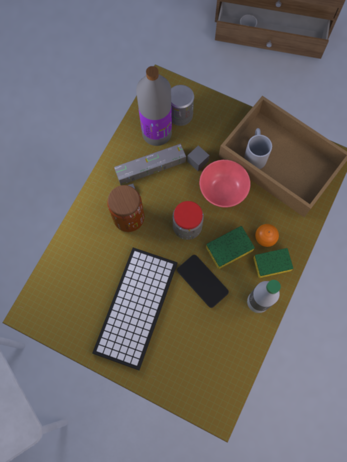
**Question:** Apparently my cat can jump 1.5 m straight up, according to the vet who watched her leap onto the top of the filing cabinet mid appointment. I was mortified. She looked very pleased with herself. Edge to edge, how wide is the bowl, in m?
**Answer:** 0.14 m.

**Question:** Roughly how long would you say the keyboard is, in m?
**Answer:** 0.3 m.

